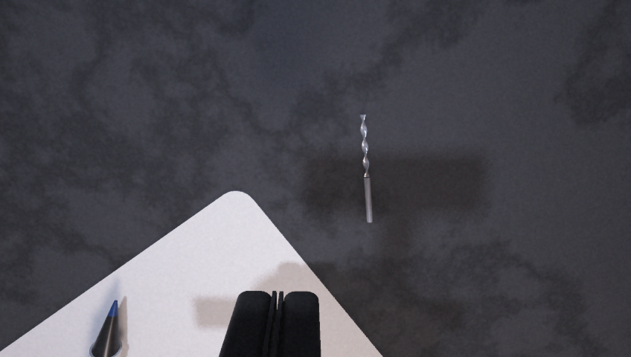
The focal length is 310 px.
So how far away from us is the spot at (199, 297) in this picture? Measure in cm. about 17.9 centimeters
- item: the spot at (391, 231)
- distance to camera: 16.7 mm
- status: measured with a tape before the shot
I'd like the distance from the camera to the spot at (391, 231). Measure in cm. About 16.7 centimeters, going by the photo. Is 16.7 mm a typo?
